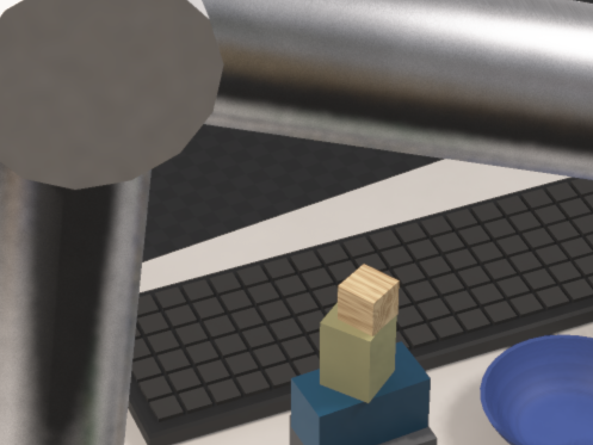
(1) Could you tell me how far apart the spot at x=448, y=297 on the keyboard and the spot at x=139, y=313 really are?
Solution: 7.8 inches.
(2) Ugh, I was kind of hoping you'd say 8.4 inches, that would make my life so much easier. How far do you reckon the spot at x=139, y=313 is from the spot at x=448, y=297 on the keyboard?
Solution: 7.8 inches.
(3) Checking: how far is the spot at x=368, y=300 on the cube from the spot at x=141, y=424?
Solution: 9.8 inches.
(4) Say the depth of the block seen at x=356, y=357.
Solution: 48.8 inches.
